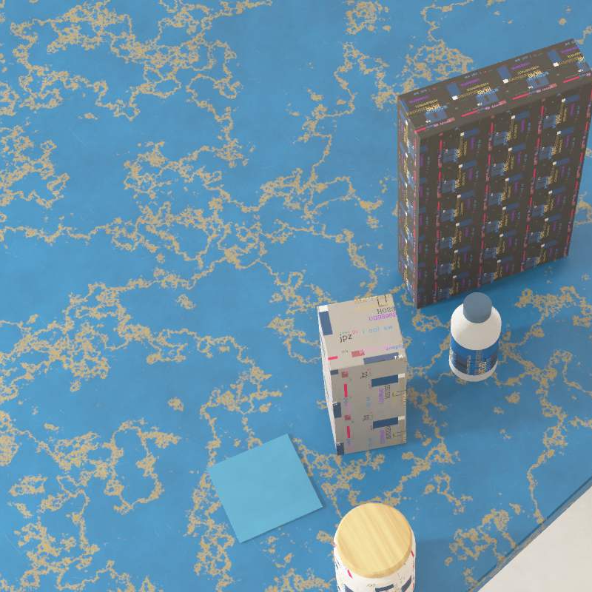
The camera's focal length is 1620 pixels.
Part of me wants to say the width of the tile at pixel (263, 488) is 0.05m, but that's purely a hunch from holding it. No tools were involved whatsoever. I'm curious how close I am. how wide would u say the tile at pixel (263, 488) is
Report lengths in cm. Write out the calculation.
Distance from the camera ~ 170.8 cm
Edges: (223, 505), (304, 470)
Apparent span = sqrt((304 - 223)**2 + (505 - 470)**2) = 88 px
Actual span = distance from the camera * apparent span / focal length = 170.8 * 88 / 1620 = 9.3 cm
